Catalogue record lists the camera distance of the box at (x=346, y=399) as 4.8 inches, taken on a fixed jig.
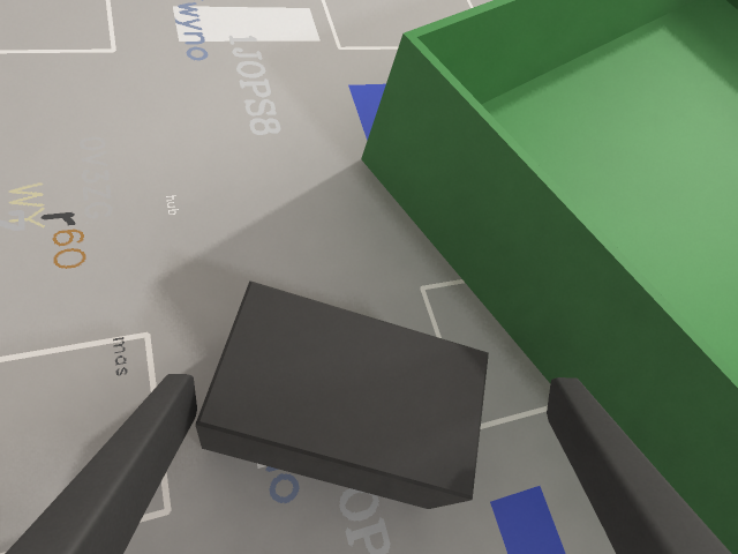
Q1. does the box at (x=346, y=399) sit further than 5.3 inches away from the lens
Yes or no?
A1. no

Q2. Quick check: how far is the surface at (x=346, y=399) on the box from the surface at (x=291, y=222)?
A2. about 3 inches

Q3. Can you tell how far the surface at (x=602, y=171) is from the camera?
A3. about 8.6 inches

